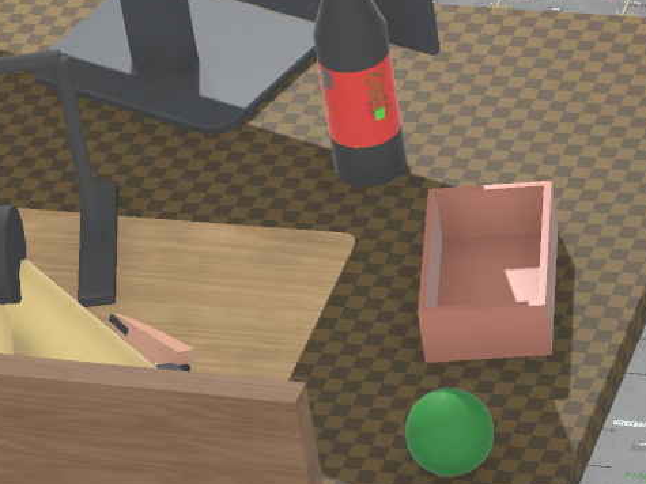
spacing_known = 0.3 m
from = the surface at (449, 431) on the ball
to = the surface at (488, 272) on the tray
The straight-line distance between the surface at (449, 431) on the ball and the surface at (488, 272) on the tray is 0.3 m.
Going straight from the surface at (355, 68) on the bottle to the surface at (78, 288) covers 0.3 m.
